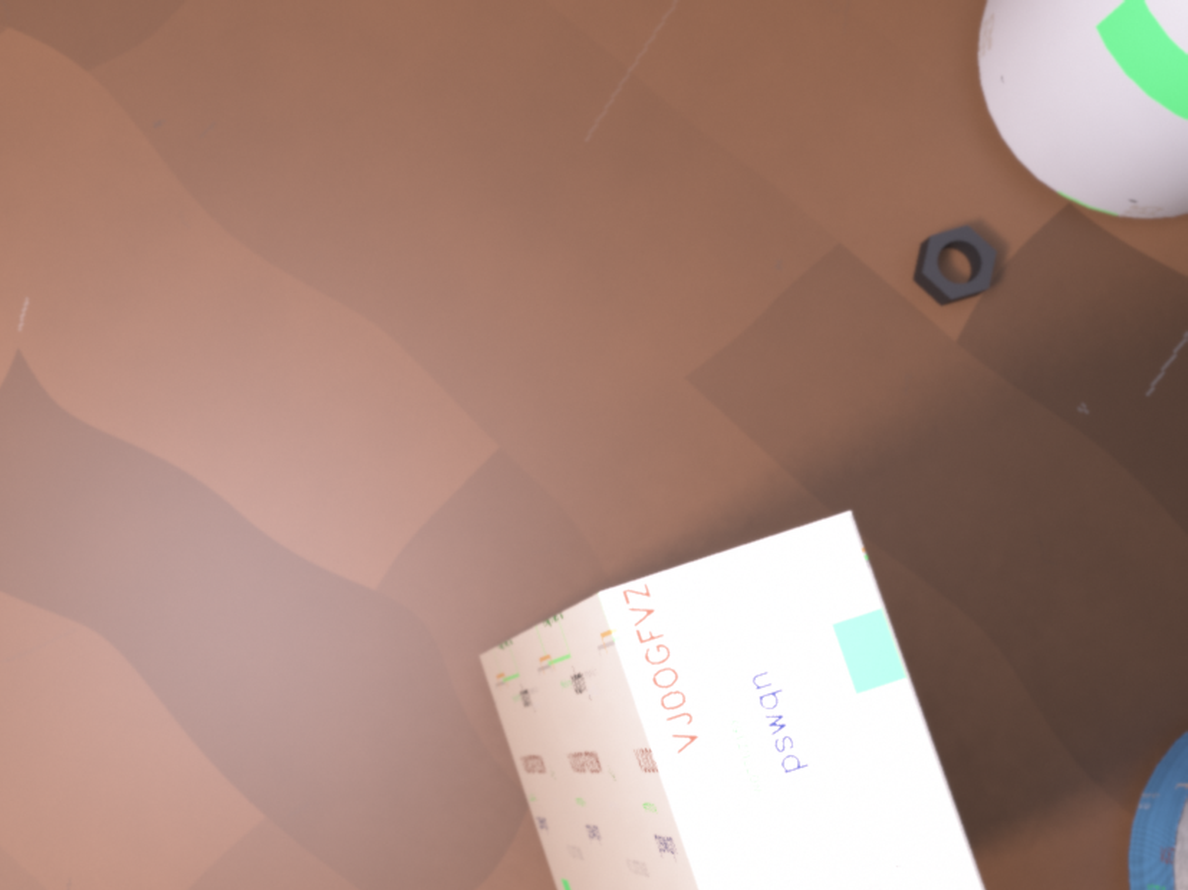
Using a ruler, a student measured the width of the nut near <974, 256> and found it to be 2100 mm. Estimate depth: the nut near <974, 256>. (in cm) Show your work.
2100 mm can't be right, so I'll go by the picture.
Physical size ≈ 1.9 cm
Endpoints: (927, 293), (982, 238)
Size in pixels = √((982 − 927)² + (293 − 238)²) = 78 px
Focal length ≈ 2290 px
Distance = focal length × physical size / size in pixels = 2290 × 1.9 / 78 = 55.8 cm
